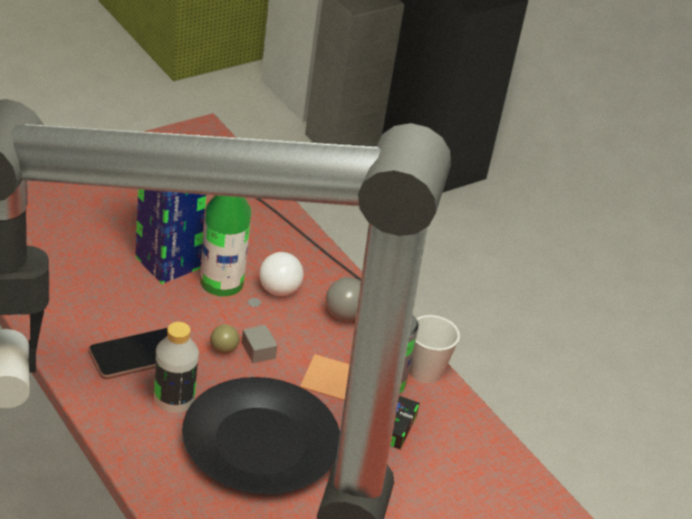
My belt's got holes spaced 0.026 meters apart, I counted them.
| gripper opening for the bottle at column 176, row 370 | 0.06 meters |
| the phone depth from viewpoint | 2.09 meters |
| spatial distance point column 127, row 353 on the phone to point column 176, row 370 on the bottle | 0.15 meters |
